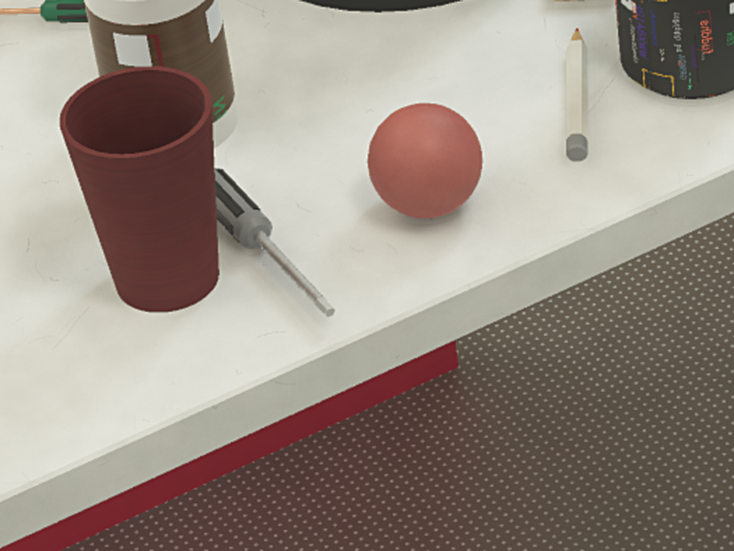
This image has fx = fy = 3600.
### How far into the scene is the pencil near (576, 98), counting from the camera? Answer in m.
1.82

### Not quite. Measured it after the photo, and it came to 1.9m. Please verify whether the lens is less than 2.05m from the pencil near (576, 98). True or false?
true

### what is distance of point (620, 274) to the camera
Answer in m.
3.07

